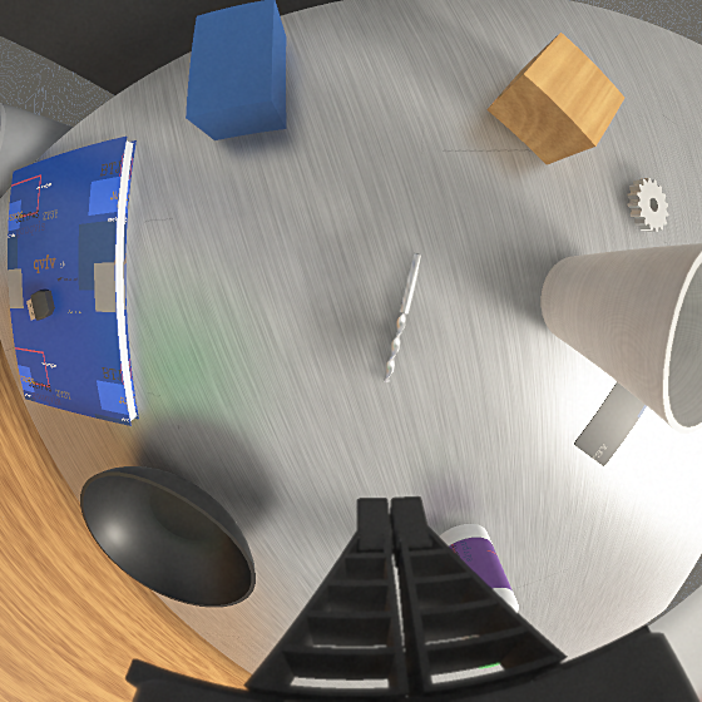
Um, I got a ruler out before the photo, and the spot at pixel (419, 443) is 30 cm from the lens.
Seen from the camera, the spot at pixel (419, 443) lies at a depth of 30 cm.
